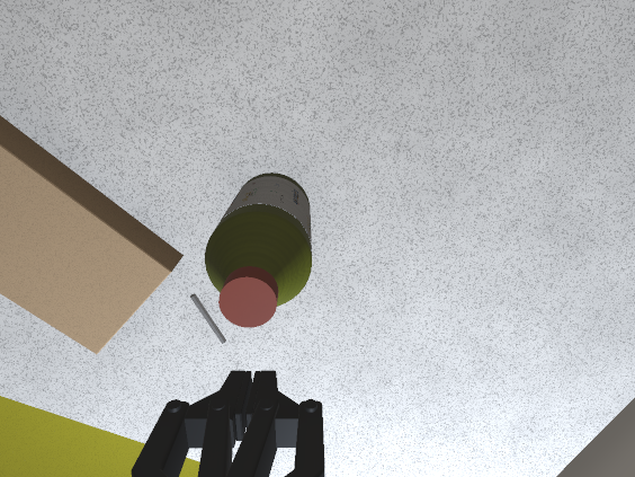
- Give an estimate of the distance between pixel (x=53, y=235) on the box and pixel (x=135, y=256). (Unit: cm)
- 6.6 cm.
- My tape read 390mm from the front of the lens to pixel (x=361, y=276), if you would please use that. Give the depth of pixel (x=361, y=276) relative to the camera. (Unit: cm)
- 39 cm.
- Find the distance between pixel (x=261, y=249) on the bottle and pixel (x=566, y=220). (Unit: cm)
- 30.9 cm.
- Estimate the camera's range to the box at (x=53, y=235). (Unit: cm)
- 32.8 cm.
